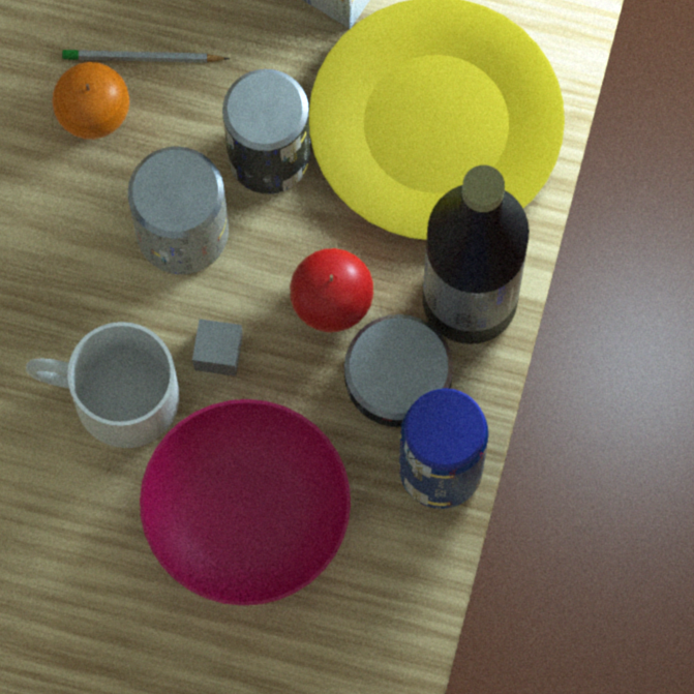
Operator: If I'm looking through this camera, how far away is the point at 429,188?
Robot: About 2.76 m.
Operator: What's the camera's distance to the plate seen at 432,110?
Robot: Its depth is about 2.78 m.
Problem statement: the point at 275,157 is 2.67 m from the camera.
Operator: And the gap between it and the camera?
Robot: Using the given value, 2.67 m.
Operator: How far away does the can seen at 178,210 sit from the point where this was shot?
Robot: It's 2.65 m away.
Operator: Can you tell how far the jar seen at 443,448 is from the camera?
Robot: That's 2.56 m.
